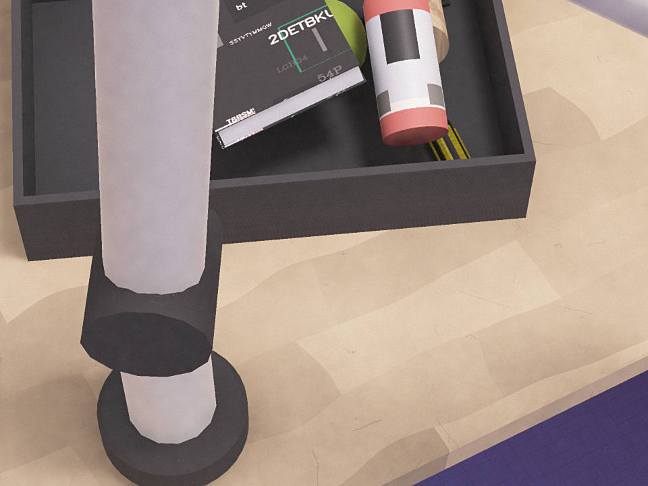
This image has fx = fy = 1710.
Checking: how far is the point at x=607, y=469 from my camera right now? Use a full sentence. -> Relative to the camera, the point at x=607, y=469 sits at a depth of 221.6 centimeters.
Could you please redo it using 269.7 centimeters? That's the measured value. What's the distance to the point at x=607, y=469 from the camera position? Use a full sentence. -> Relative to the camera, the point at x=607, y=469 sits at a depth of 269.7 centimeters.
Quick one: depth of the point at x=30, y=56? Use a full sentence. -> In camera coordinates, the point at x=30, y=56 has a depth of 166.7 centimeters.
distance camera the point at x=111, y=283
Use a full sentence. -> Relative to the camera, the point at x=111, y=283 sits at a depth of 123.5 centimeters.
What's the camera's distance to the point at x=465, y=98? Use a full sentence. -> In camera coordinates, the point at x=465, y=98 has a depth of 167.2 centimeters.
